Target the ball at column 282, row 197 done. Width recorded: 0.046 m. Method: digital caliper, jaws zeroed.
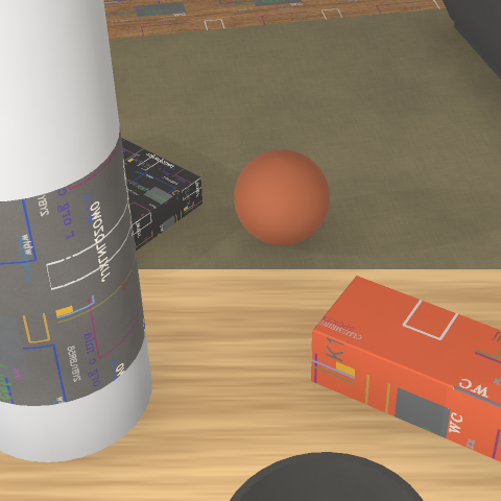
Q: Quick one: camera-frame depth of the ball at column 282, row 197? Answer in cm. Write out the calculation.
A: Actual size ≈ 4.6 cm (your figure)
Edges: (248, 164), (315, 231)
Size in the image = √((315 - 248)² + (231 - 164)²) = 95 px
Focal length ≈ 1030 px
Distance = focal length · actual size / size in the image = 1030 · 4.6 / 95 = 49.9 cm
